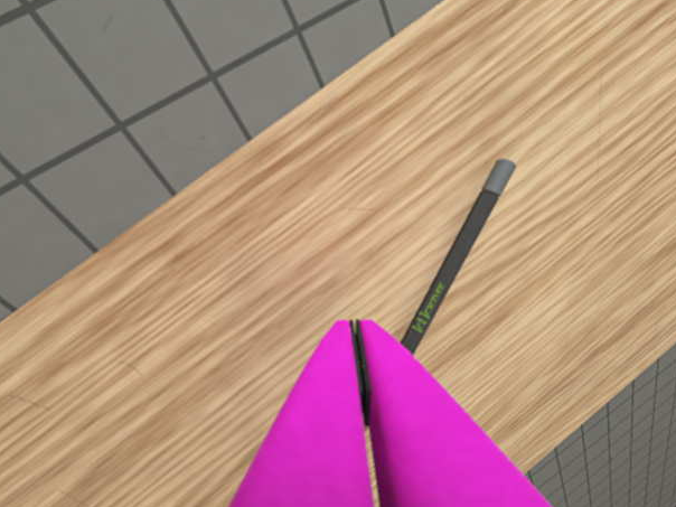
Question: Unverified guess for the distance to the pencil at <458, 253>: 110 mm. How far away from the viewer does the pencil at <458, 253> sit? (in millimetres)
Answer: 129 mm.

